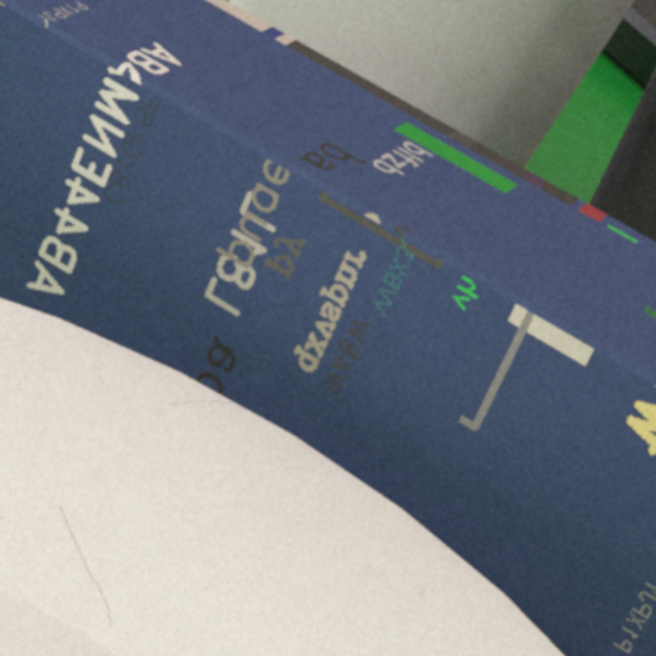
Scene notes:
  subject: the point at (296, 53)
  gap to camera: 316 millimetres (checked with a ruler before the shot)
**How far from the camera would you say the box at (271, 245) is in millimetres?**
291

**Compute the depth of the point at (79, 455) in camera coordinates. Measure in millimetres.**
272

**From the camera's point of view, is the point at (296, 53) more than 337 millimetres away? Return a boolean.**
false

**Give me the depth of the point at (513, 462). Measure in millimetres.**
286

